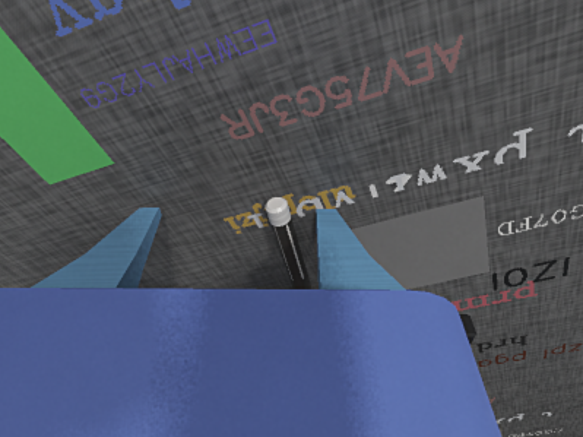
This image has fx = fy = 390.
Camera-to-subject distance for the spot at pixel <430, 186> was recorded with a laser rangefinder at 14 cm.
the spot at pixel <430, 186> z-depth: 14 cm
